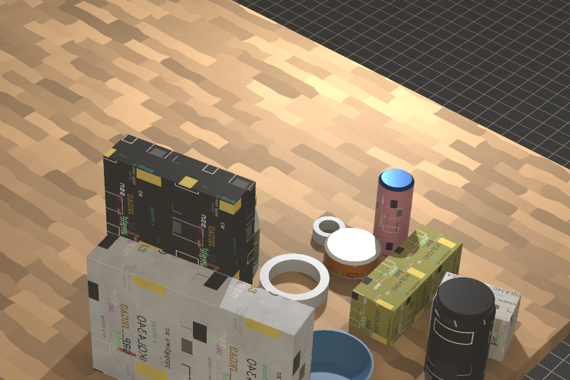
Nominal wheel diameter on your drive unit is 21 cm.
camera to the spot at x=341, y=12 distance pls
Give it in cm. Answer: 389
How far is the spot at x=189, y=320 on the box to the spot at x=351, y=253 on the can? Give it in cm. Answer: 39
